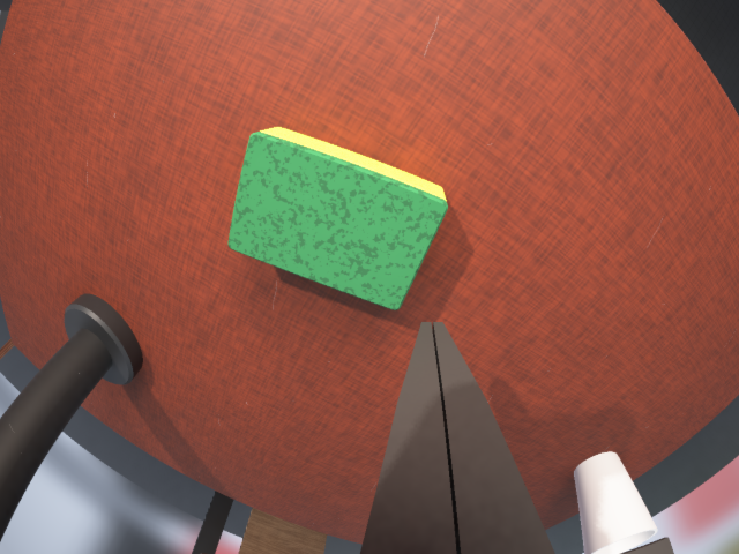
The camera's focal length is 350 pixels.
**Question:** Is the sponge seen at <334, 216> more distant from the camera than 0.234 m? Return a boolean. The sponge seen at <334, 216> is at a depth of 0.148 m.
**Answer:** false

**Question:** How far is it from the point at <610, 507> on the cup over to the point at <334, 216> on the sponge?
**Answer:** 0.327 m

